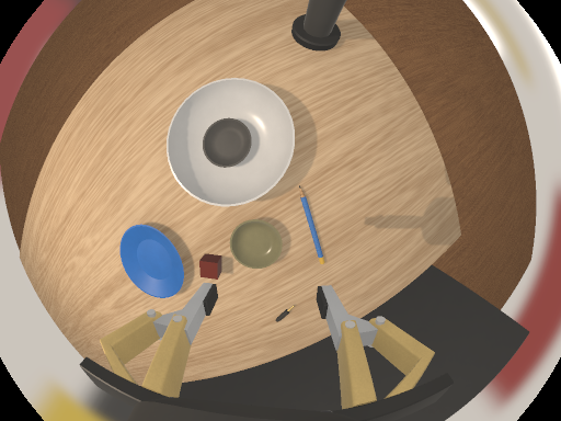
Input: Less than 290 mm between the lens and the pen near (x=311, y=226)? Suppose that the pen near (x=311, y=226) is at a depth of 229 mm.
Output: Yes.
